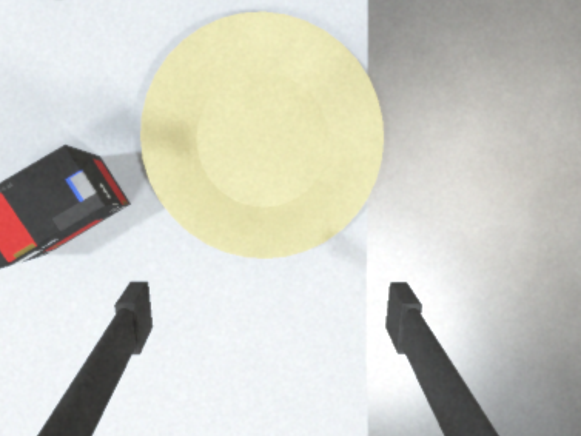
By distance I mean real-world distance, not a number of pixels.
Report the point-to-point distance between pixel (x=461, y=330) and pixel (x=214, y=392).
Measured point to point, pixel (x=461, y=330) and pixel (x=214, y=392) are 0.227 m apart.

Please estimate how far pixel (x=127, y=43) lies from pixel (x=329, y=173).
Measured in 3D, the distance from pixel (x=127, y=43) to pixel (x=329, y=173) is 0.192 m.

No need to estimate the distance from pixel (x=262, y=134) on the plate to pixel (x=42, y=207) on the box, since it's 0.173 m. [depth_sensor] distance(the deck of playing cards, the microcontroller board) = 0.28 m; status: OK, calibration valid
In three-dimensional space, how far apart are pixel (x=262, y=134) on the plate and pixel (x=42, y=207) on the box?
As the crow flies, pixel (x=262, y=134) on the plate to pixel (x=42, y=207) on the box is 0.173 m.

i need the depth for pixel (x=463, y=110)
Seen from the camera, pixel (x=463, y=110) lies at a depth of 0.393 m.

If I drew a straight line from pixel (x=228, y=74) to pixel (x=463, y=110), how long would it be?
The segment joining pixel (x=228, y=74) and pixel (x=463, y=110) has a length of 0.204 m.

